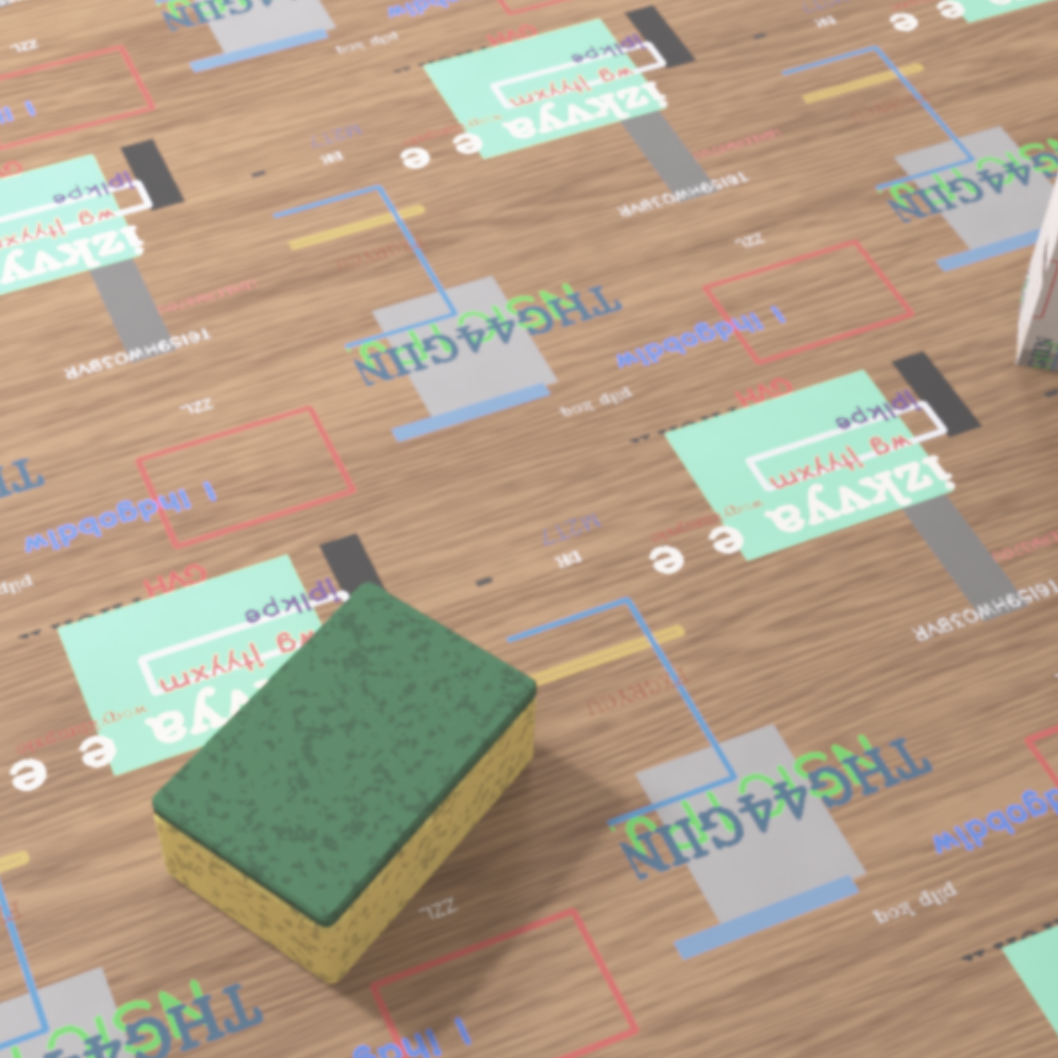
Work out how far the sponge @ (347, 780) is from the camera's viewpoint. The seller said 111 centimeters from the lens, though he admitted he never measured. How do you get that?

Physical size ≈ 7.1 cm
Edges: (256, 693), (444, 857)
Size in the image = √((444 − 256)² + (857 − 693)²) = 249 px
Focal length ≈ 2020 px
Distance from the camera = focal length × physical size / size in the image = 2020 × 7.1 / 249 = 57.6 cm
